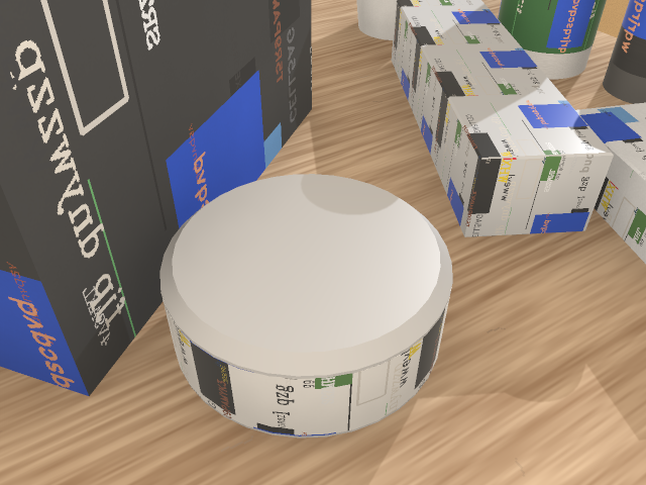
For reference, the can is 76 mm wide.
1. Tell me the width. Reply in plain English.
For the can, the width is 76 mm.
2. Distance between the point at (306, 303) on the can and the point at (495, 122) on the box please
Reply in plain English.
Straight-line distance, the point at (306, 303) on the can to the point at (495, 122) on the box: 118 mm.
